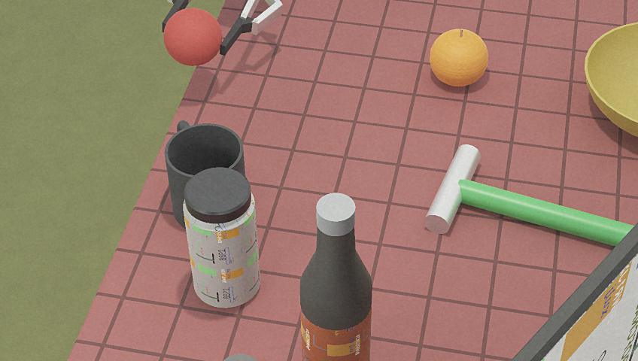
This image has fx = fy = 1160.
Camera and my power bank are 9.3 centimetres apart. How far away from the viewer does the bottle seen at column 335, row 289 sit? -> 92.2 centimetres
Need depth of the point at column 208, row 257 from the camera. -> 105.4 centimetres
